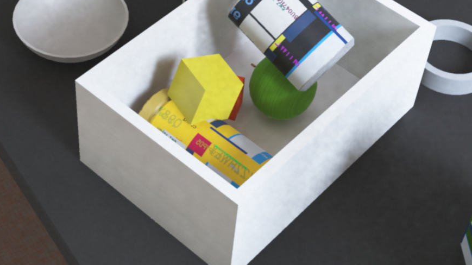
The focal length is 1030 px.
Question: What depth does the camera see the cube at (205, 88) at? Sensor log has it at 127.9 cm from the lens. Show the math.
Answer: Distance ≈ 127.9 cm (given)
No estimate is needed, so the answer is 127.9 cm.
